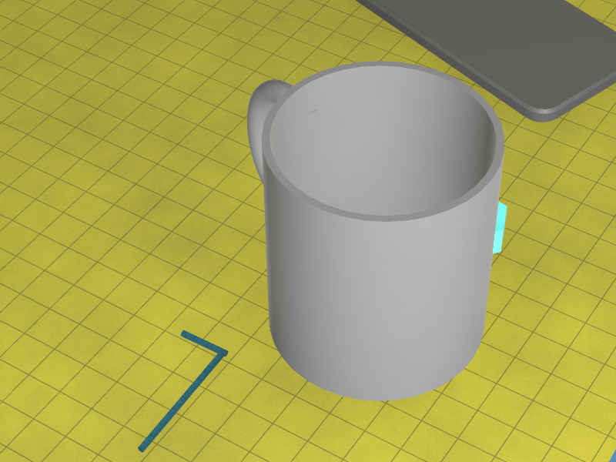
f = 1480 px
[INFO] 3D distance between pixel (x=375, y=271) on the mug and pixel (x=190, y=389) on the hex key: 10cm.
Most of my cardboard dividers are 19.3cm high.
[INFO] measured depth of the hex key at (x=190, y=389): 58.2cm.
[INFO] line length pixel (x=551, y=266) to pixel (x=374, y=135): 10cm.
